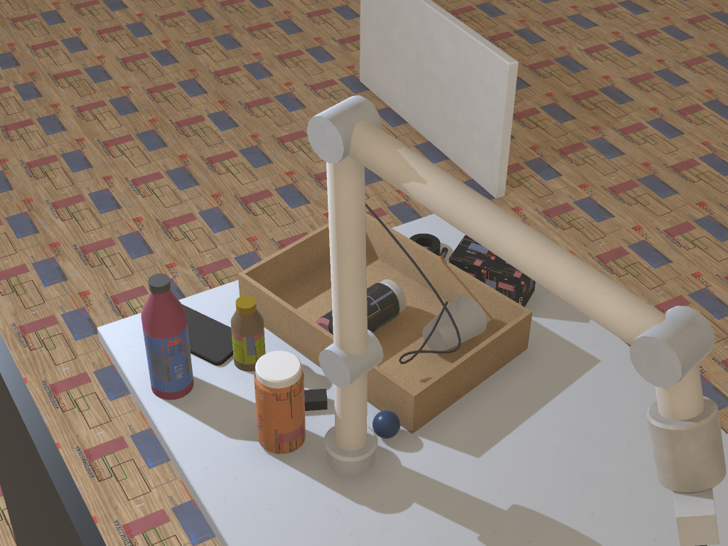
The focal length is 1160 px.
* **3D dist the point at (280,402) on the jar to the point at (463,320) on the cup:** 0.35 m
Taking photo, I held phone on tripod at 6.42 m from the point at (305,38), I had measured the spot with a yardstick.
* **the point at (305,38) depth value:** 6.42 m
